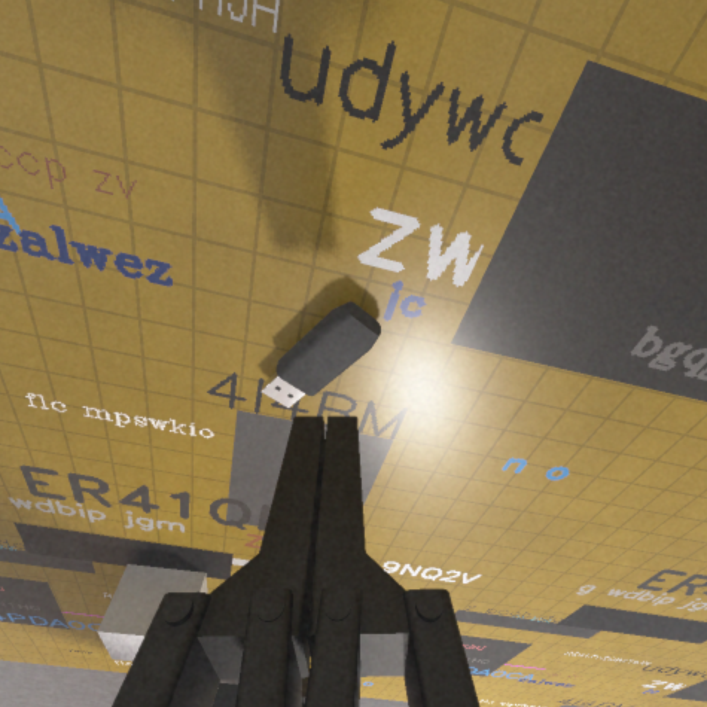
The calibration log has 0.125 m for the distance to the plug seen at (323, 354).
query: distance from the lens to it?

0.125 m

